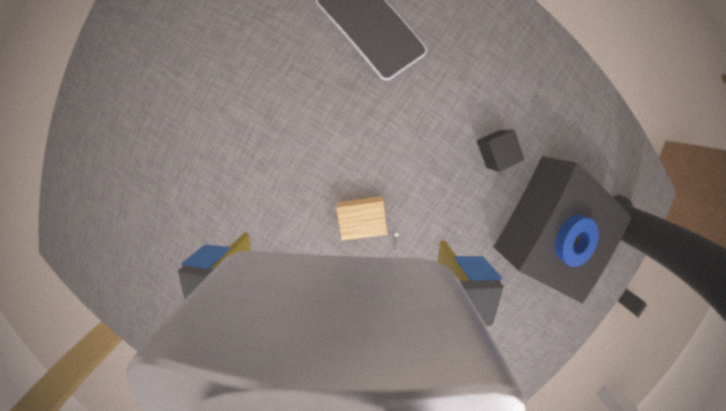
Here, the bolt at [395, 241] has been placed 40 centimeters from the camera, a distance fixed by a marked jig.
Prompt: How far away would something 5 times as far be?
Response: 200 centimeters.

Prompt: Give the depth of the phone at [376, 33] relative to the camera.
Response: Approximately 32.8 centimeters.

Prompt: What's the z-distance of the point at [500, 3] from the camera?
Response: Approximately 31.9 centimeters.

